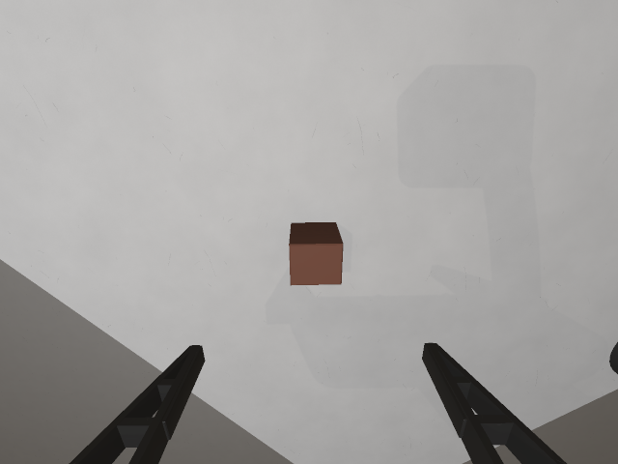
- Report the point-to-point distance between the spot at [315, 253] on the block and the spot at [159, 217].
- 15 centimeters
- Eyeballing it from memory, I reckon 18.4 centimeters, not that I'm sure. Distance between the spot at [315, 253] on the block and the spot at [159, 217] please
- 15 centimeters
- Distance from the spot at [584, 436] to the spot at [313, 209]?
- 274.1 centimeters
